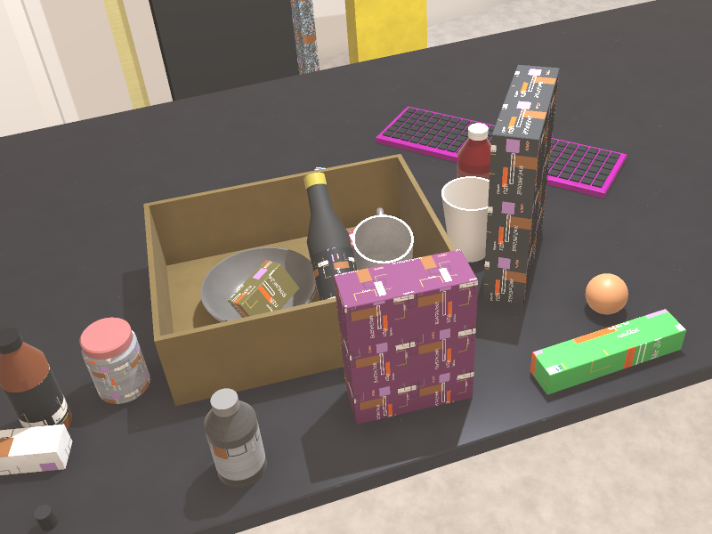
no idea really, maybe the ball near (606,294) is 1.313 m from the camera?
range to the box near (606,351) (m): 0.992
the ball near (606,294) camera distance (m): 1.058
